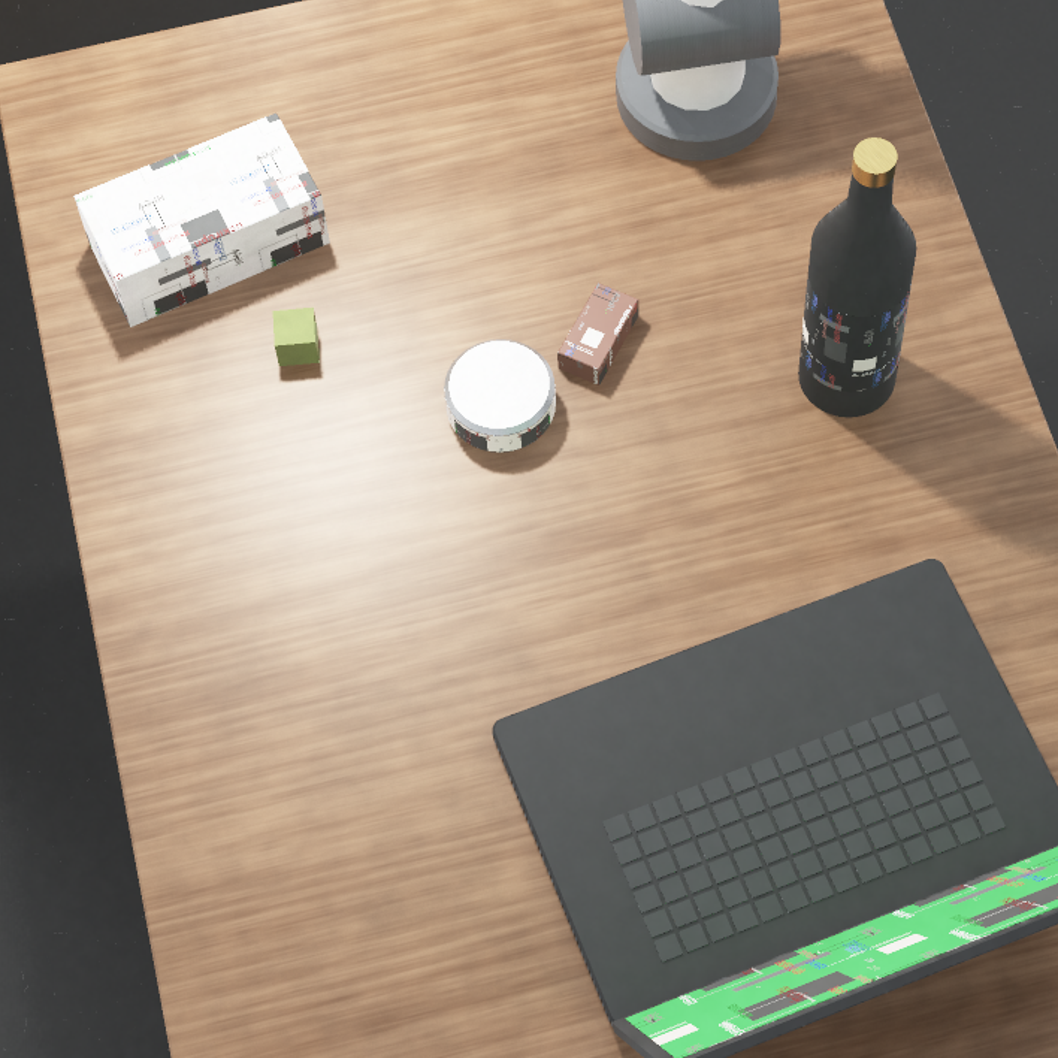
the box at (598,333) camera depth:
2.15 m
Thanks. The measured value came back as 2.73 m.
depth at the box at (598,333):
2.73 m
